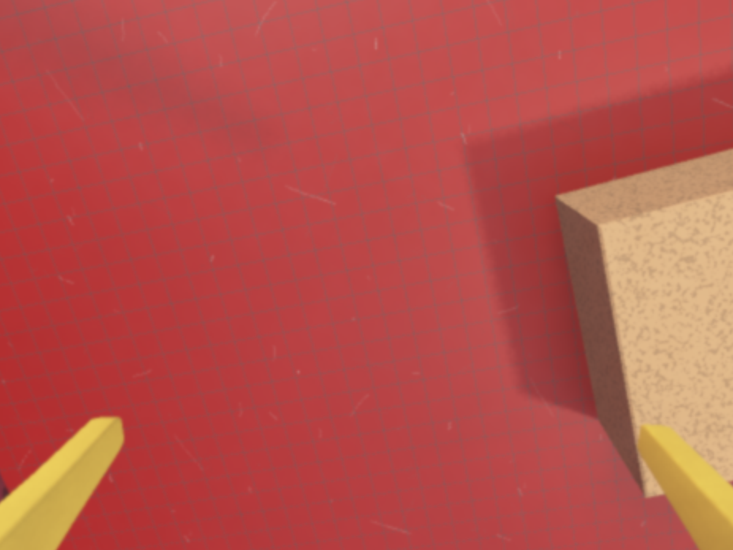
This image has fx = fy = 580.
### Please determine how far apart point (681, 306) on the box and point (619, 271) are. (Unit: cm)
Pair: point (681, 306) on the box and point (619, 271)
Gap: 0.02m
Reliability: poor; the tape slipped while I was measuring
2.2 cm

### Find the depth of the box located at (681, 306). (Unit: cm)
16.9 cm

